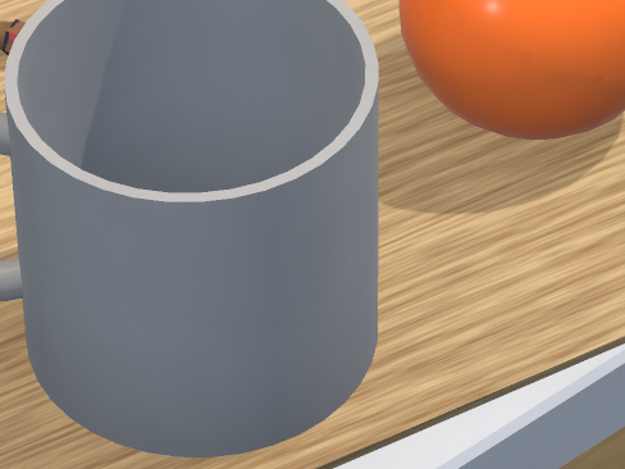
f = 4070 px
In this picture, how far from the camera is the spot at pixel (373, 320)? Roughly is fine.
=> 0.98 metres
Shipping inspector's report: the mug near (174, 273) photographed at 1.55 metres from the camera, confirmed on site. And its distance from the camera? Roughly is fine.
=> 1.55 metres
